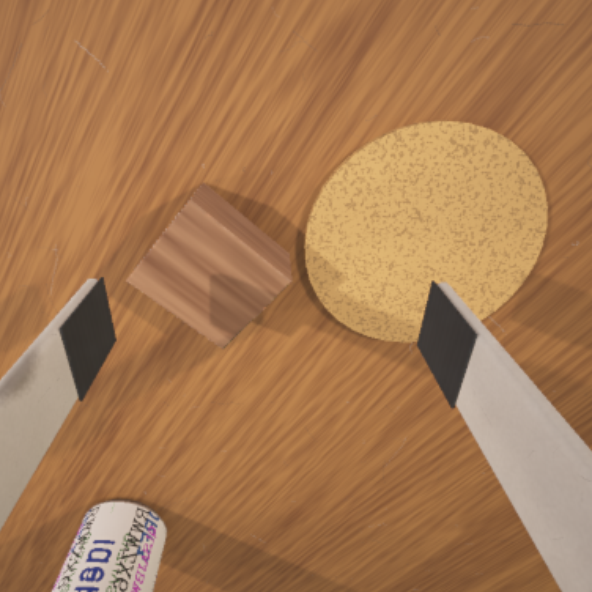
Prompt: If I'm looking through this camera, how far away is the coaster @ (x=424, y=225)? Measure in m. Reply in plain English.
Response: 0.161 m.

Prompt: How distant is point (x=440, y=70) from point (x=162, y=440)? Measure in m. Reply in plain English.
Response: It's about 0.22 m.

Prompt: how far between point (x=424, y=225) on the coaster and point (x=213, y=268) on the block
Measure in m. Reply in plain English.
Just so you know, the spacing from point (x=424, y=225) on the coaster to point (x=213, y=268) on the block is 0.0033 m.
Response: Roughly 0.086 m. The 0.0033 m figure must have the wrong number or unit.

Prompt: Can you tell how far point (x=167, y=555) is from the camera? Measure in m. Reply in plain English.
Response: That's 0.27 m.

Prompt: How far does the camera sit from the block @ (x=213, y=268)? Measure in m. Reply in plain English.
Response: 0.137 m, roughly.

